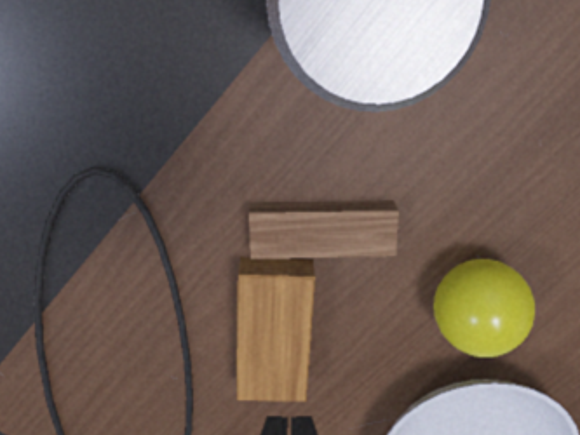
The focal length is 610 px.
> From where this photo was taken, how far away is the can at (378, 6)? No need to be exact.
20 centimetres from the camera.
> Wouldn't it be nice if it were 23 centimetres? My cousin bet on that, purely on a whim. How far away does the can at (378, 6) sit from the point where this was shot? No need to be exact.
It's 20 centimetres away.
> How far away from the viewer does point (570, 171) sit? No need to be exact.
34 centimetres or so.
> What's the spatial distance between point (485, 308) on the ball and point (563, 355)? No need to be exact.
It's about 11 centimetres.
